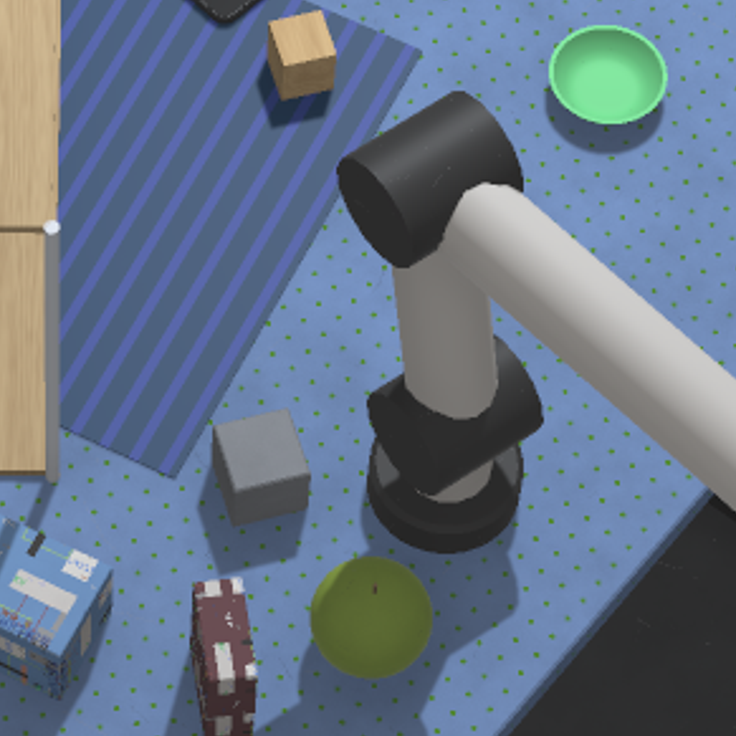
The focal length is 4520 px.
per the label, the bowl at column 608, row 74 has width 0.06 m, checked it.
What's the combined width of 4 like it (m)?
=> 0.24 m
